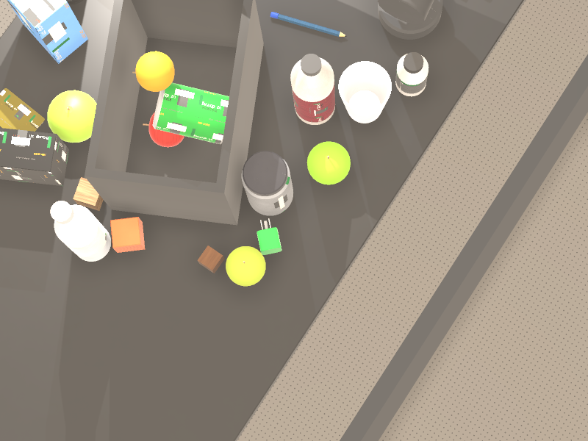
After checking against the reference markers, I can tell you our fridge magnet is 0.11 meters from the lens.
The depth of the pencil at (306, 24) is 2.17 meters.
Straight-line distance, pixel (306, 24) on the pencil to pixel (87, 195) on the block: 0.44 meters.
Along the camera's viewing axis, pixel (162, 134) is 2.09 meters out.
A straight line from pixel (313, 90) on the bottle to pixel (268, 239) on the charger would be 0.25 meters long.
